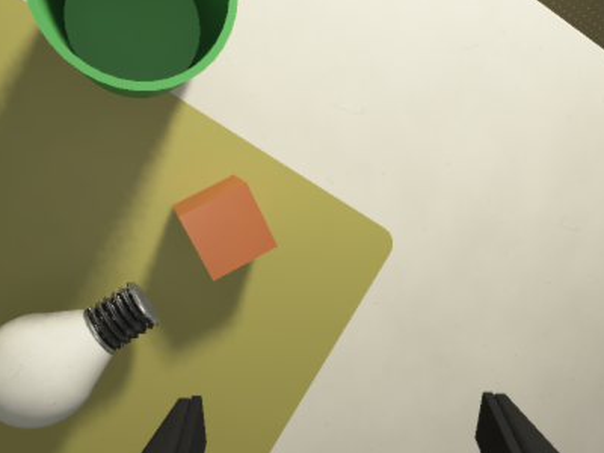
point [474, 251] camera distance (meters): 0.346
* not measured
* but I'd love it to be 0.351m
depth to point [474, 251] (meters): 0.346
